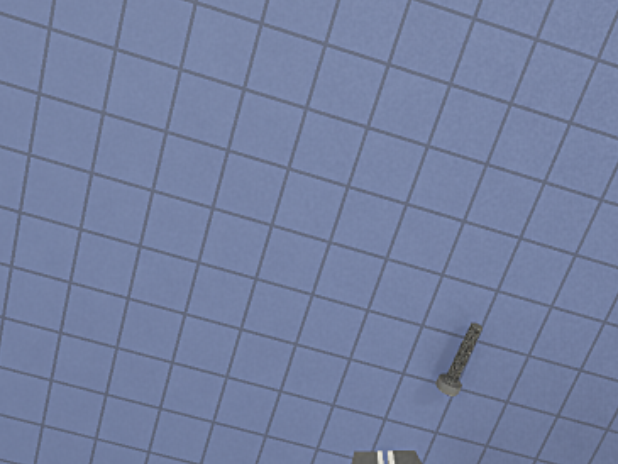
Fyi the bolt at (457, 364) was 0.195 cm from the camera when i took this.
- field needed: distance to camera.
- Roughly 0.195 m. The 0.195 cm figure must have the wrong number or unit.
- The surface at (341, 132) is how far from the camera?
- Approx. 0.178 m
